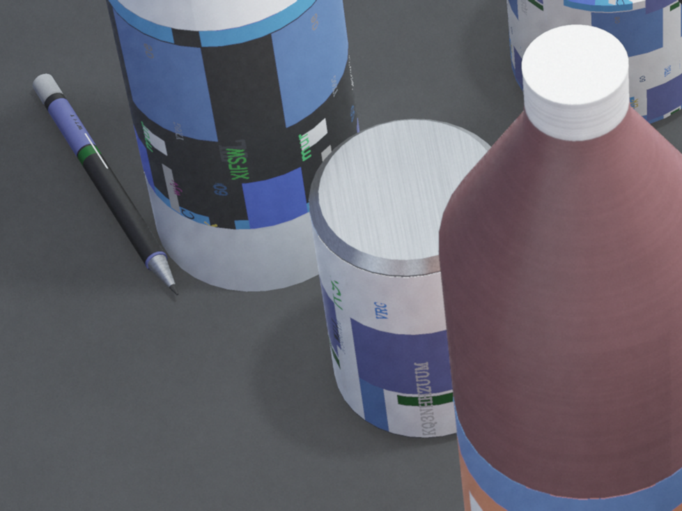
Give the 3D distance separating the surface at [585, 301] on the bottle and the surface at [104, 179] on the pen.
approx. 40 centimeters
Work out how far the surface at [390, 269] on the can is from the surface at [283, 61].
approx. 9.4 centimeters
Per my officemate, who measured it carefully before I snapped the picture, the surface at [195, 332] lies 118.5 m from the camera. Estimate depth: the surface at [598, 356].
approx. 87.5 centimeters
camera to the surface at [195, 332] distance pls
Roughly 118.5 centimeters. The 118.5 m figure must have the wrong number or unit.
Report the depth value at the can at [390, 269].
approx. 106 centimeters
